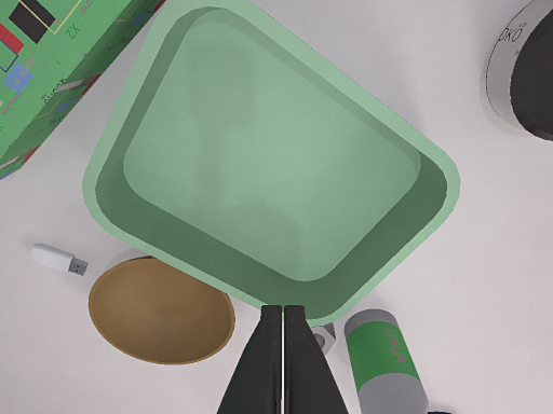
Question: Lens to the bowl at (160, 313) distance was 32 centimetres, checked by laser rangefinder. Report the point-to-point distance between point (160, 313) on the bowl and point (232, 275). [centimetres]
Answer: Approximately 10.7 cm.

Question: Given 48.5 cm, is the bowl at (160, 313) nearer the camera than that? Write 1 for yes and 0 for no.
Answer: 1

